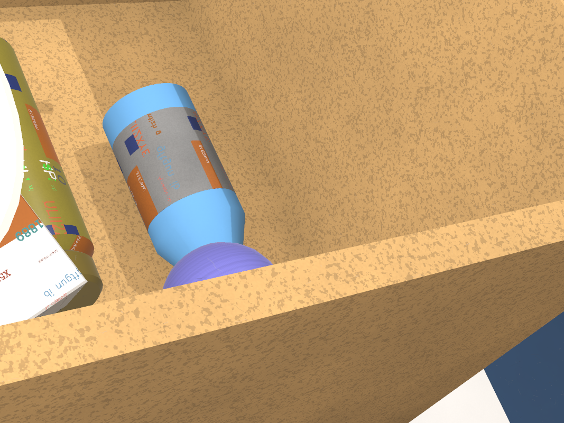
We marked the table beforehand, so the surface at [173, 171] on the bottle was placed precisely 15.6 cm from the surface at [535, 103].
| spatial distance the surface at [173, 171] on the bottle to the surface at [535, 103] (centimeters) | 15.6 |
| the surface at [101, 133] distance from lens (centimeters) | 48.6 |
